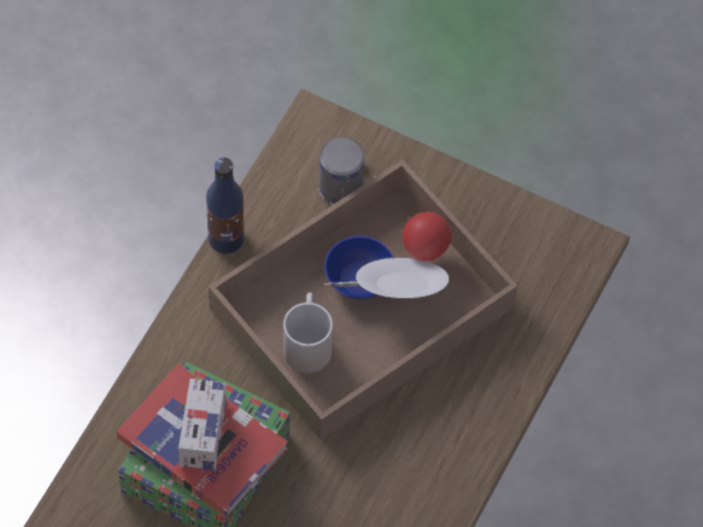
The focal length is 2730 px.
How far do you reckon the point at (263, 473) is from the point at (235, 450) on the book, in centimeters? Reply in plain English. About 6 cm apart.
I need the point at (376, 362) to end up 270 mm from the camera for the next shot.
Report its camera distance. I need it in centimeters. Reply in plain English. Estimated at 443 cm.
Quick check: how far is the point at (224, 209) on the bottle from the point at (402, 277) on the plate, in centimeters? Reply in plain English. About 31 cm, straight-line.
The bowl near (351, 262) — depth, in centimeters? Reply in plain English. Around 451 cm.
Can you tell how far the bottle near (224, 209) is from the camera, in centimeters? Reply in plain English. 440 cm or so.
